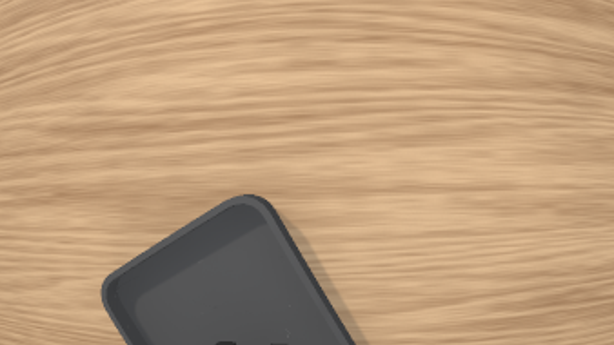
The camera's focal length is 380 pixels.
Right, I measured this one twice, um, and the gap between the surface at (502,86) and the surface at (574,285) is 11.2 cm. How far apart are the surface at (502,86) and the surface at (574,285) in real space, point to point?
11.2 cm
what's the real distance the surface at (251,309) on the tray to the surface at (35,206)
Around 14 cm
